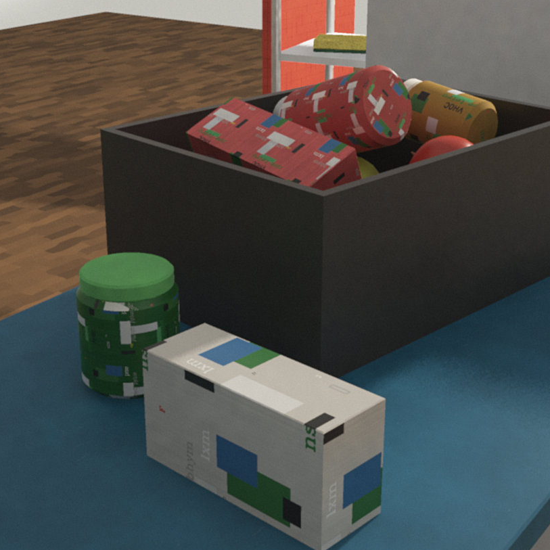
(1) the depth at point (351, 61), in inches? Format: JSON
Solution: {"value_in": 81}
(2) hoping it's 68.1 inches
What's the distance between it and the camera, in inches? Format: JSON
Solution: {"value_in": 81}
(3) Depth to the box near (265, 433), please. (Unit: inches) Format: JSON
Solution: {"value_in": 27.8}
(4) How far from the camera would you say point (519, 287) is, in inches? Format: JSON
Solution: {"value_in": 43.6}
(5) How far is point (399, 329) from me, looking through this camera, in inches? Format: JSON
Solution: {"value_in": 38.4}
